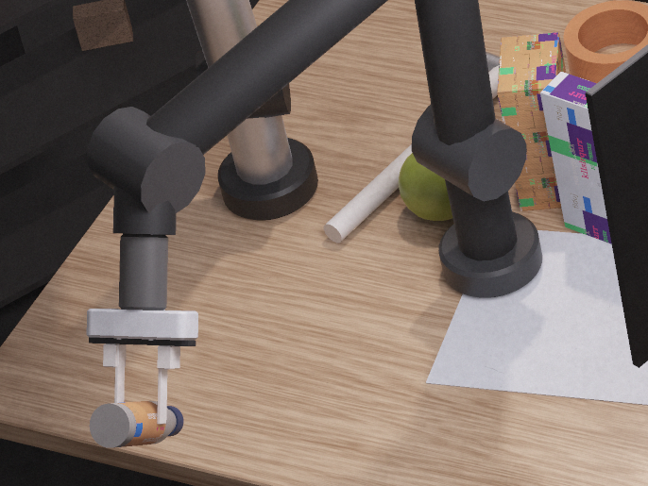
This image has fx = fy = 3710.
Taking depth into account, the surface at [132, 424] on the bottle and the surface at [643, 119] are 58 cm apart.
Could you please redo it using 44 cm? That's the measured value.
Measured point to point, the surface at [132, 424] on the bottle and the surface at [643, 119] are 44 cm apart.
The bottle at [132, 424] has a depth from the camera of 266 cm.
